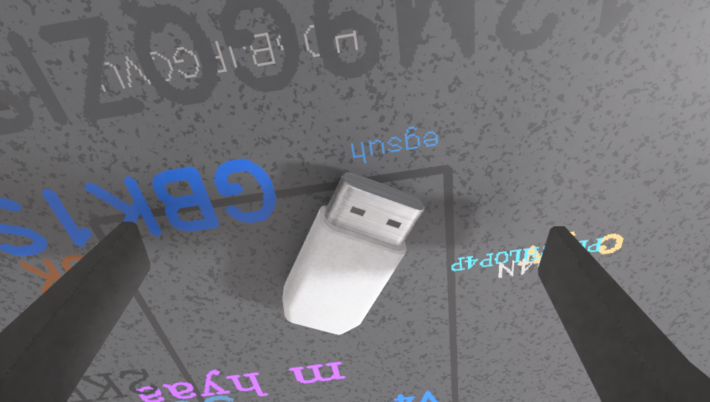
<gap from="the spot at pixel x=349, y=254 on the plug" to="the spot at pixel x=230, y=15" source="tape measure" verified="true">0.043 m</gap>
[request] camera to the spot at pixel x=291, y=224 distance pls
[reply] Approximately 0.082 m
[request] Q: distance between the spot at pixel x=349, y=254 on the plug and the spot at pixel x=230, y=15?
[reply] 0.043 m
